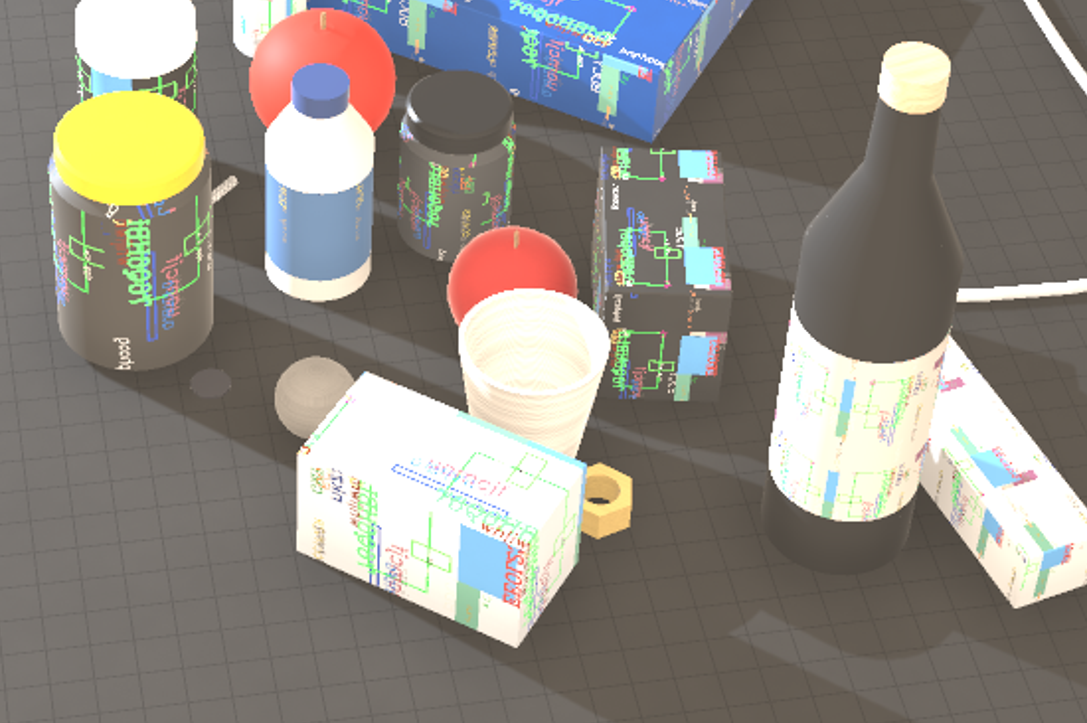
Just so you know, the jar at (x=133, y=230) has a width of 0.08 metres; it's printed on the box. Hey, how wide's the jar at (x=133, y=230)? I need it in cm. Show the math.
Physical span ≈ 8.0 cm (your figure)
No estimate is needed, so the answer is 8.0 cm.
